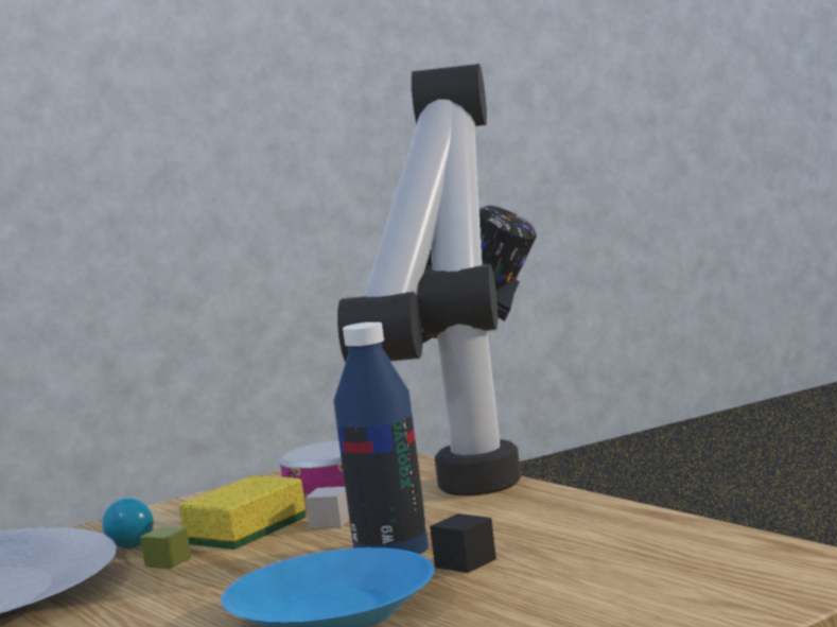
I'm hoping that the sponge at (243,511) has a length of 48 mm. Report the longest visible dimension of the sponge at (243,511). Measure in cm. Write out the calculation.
Depth ≈ 124.1 cm
Endpoints: (187, 534), (302, 488)
Span in pixels = √((302 - 187)² + (534 - 488)²) = 124 px
Focal length ≈ 1430 px
Real span = depth × span in pixels / focal length = 124.1 × 124 / 1430 = 10.8 cm
